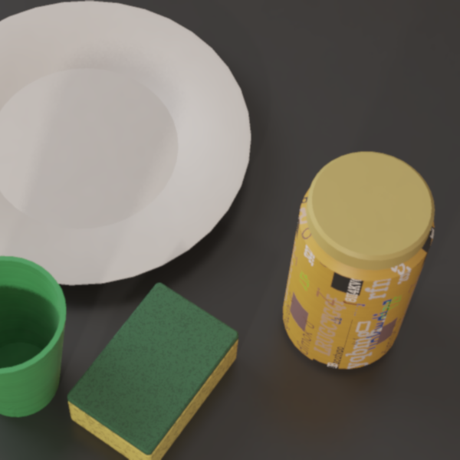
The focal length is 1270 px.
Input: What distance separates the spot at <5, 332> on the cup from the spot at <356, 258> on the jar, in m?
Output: 0.237 meters
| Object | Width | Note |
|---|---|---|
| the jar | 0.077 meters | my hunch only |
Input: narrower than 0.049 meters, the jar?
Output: No
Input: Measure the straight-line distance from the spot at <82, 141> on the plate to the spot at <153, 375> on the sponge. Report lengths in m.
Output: 0.196 meters
